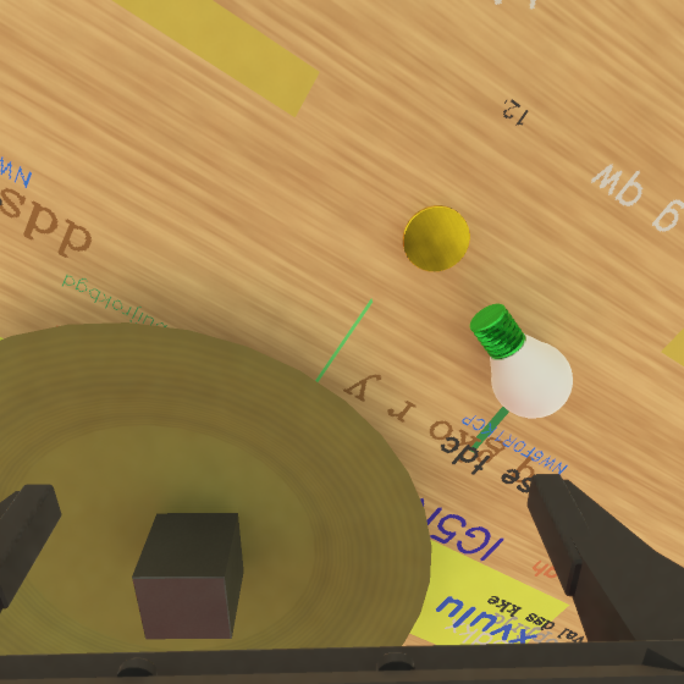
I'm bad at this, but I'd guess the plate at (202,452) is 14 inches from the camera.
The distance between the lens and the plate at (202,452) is 7.7 inches.
